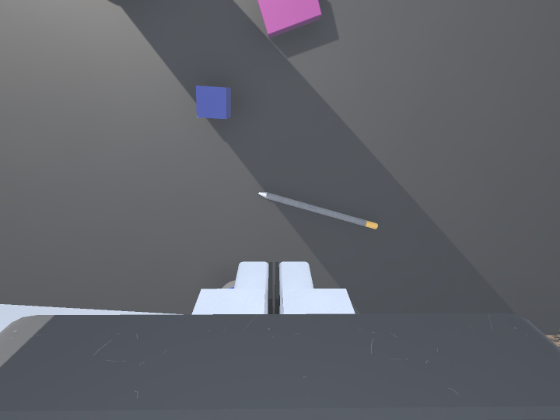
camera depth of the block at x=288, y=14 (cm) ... 27.7
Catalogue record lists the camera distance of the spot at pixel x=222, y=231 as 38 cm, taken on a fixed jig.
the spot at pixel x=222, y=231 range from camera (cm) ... 38
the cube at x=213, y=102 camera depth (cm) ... 30
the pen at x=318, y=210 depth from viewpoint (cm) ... 36.2
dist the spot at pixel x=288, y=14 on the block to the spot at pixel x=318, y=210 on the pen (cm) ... 19.6
